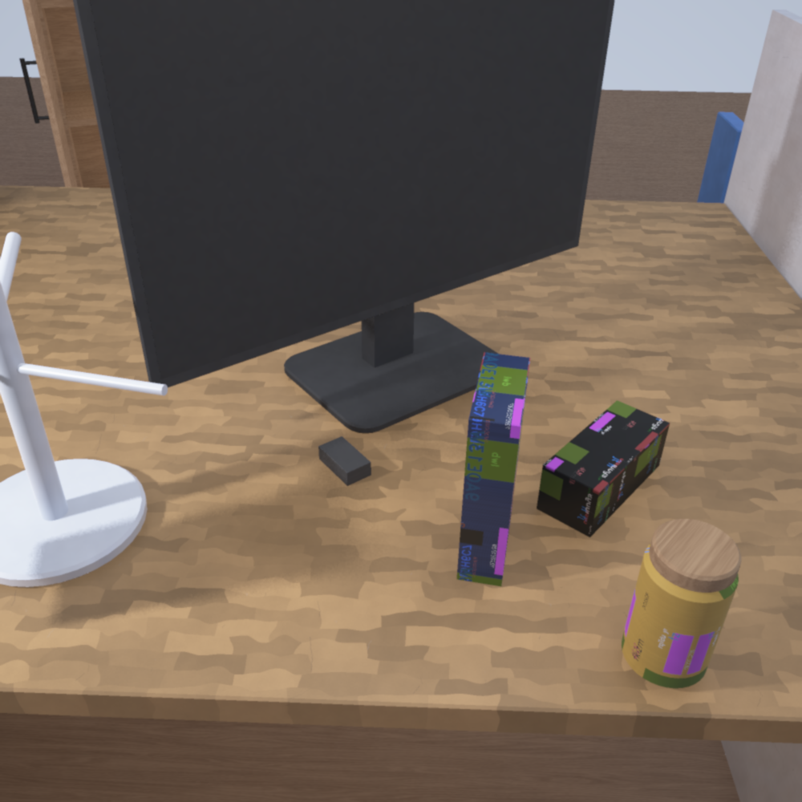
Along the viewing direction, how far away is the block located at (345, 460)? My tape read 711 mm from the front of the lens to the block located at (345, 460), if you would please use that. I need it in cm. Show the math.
Distance from the camera ≈ 71.1 cm (as stated)
No estimate is needed, so the answer is 71.1 cm.
